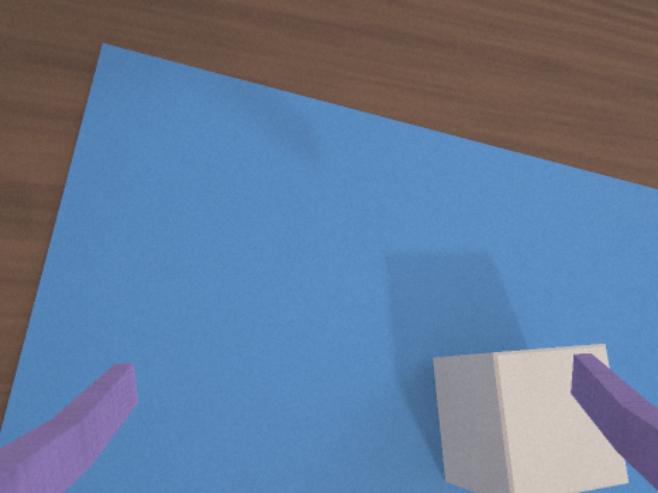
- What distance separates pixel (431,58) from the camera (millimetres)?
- Relative to the camera, pixel (431,58) sits at a depth of 256 mm.
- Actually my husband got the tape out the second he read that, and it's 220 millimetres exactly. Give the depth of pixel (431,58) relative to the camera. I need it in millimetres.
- The distance from the camera to pixel (431,58) is 220 mm.
